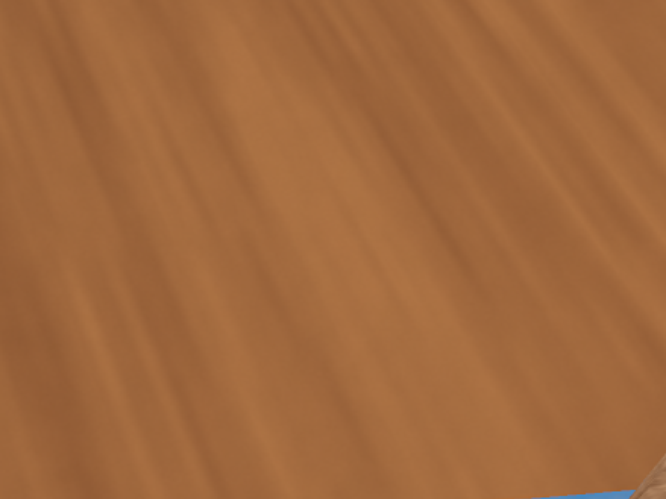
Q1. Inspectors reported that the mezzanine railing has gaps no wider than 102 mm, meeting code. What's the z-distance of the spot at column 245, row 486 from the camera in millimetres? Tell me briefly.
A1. 278 mm.

